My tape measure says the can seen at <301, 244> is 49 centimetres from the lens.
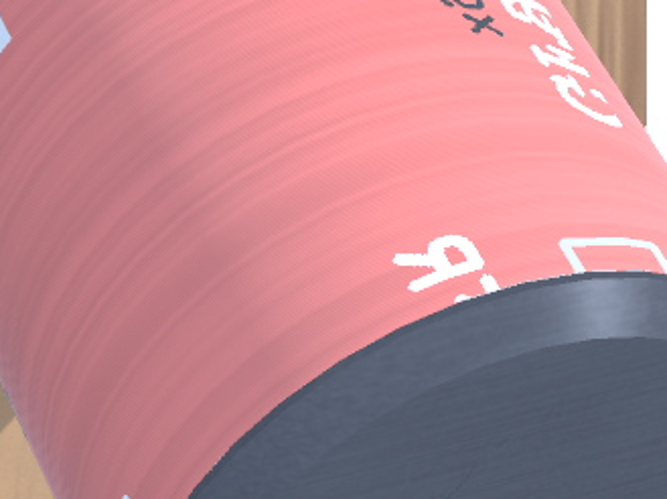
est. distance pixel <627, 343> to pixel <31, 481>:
57.3 centimetres
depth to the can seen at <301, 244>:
49 centimetres
